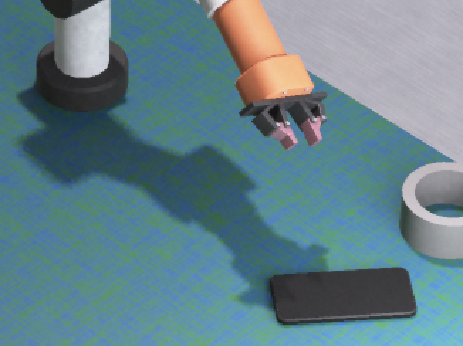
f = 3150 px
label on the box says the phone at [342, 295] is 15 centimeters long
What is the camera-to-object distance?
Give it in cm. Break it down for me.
True span = 15.0 cm (from the question)
Opposite edges: (272, 300), (413, 291)
Span in the image = sqrt((413 - 272)^2 + (300 - 291)^2) = 141 px
Distance from the camera = focal length * true span / span in the image = 3150 * 15.0 / 141 = 335.1 cm
